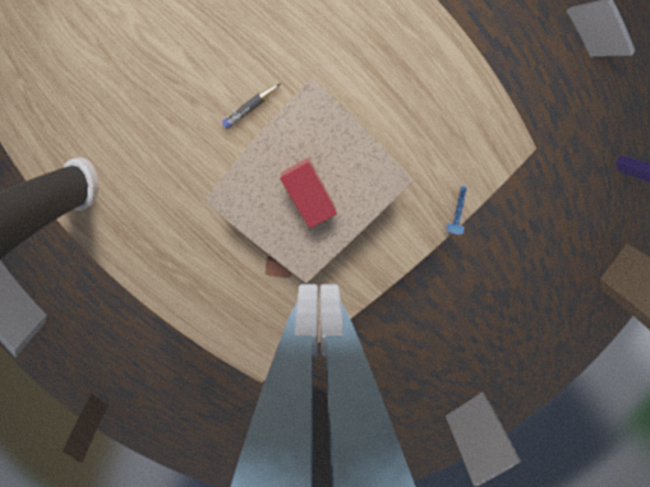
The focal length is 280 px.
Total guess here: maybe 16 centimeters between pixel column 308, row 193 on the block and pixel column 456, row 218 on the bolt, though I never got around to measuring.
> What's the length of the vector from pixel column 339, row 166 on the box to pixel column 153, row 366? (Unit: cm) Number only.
219.8
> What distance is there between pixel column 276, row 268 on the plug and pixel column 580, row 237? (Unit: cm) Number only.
225.8
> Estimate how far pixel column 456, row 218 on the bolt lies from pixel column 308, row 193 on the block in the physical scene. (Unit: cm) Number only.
26.3
